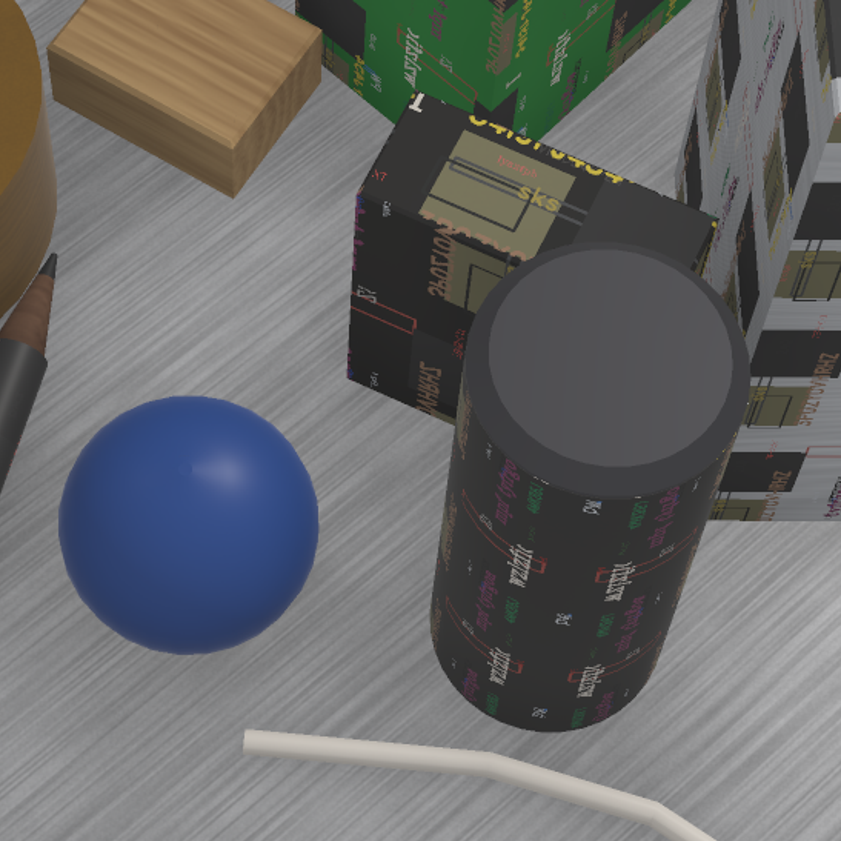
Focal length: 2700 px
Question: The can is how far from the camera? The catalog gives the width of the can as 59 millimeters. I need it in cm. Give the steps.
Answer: True size ≈ 5.9 cm (from the question)
Edges: (452, 445), (703, 528)
Apparent size = sqrt((703 - 452)^2 + (528 - 445)^2) = 264 px
Depth = focal length * true size / apparent size = 2700 * 5.9 / 264 = 60.3 cm
